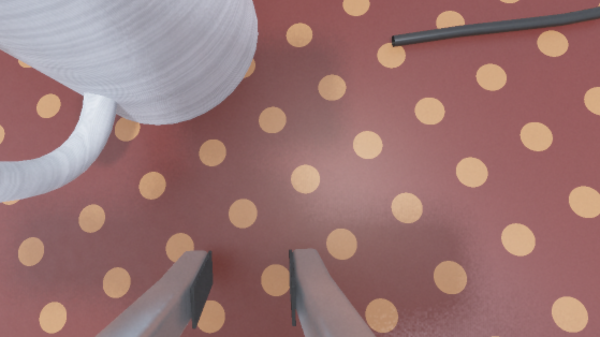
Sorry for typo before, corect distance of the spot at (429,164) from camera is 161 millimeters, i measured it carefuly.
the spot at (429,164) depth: 161 millimeters
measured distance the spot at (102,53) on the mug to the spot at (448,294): 168 millimeters
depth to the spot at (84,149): 127 millimeters
